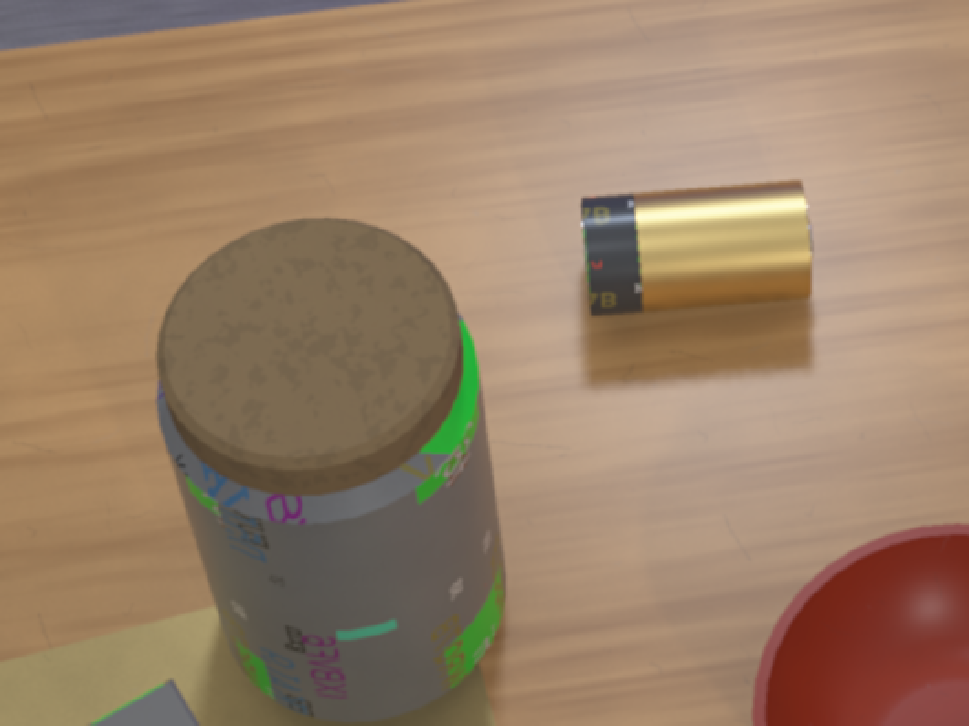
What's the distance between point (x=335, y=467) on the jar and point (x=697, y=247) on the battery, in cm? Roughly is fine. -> 17 centimetres
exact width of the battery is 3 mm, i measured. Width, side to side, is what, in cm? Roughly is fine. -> About 3 centimetres, going by the photo. Is 3 mm a typo?
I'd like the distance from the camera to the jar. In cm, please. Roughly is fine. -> 59 centimetres
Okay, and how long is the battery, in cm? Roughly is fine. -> 6 centimetres
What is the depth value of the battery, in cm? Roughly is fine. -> 73 centimetres
